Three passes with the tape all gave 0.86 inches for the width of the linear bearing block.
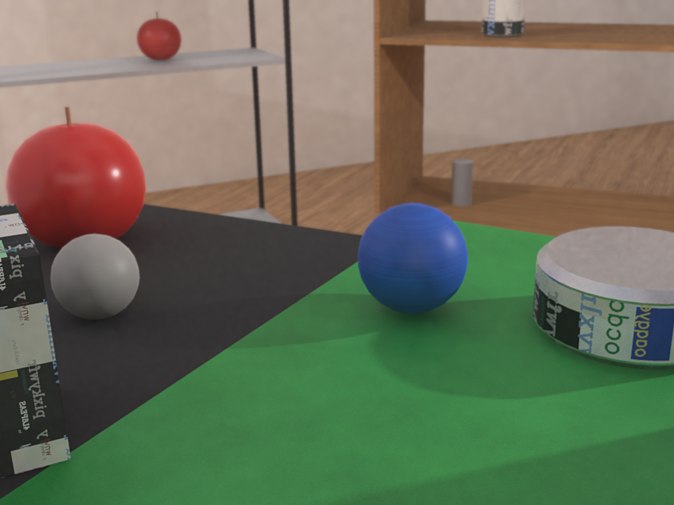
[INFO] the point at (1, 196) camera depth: 101 inches
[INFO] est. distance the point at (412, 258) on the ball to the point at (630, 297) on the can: 4 inches
